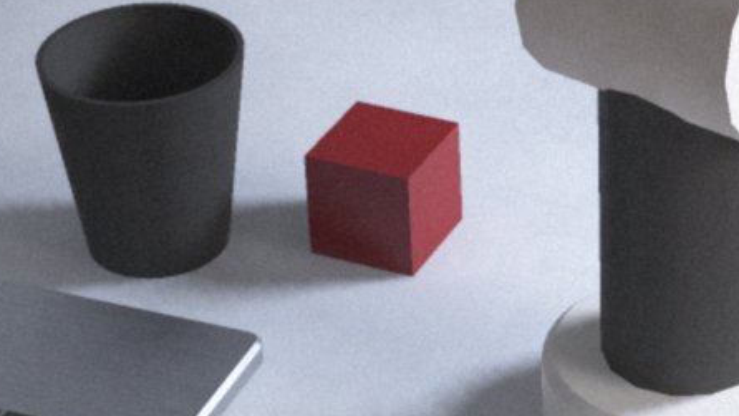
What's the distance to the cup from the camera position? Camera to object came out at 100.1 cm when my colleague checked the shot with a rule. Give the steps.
Distance from the camera = 100.1 cm (as stated)
There's nothing to calculate: the depth is 100.1 cm.
